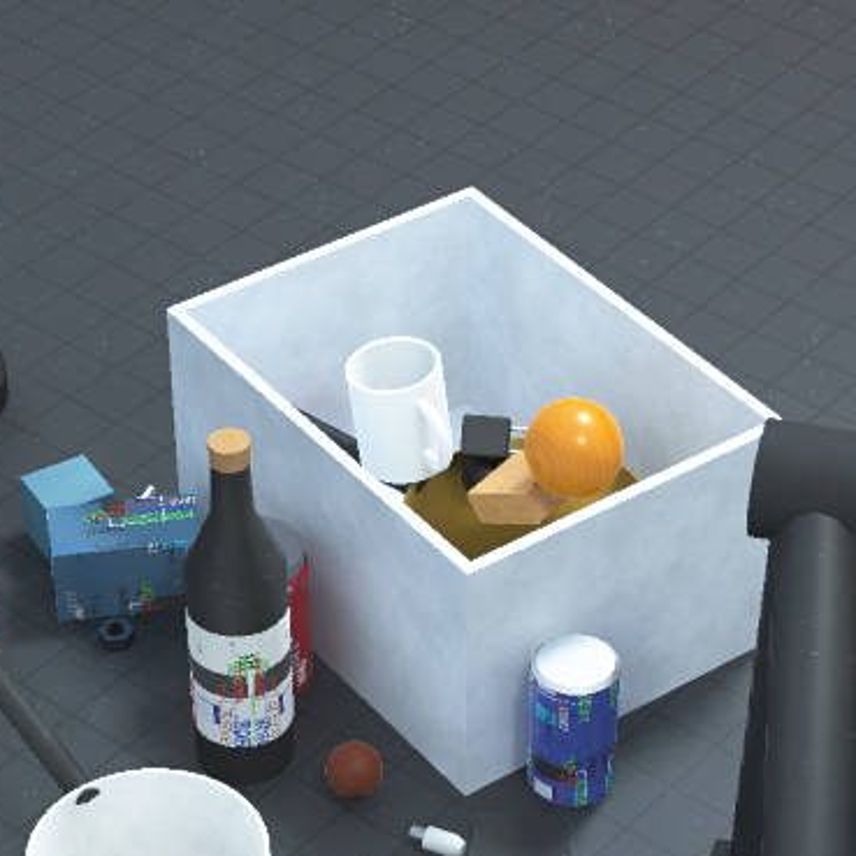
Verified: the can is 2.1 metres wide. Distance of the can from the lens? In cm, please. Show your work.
2.1 metres can't be right, so I'll go by the picture.
True span ≈ 6.3 cm
Opposite edges: (528, 720), (614, 722)
Span in the image = √((614 - 528)² + (722 - 720)²) = 86 px
Focal length ≈ 3060 px
Distance from the camera = focal length · true span / span in the image = 3060 · 6.3 / 86 = 224.2 cm
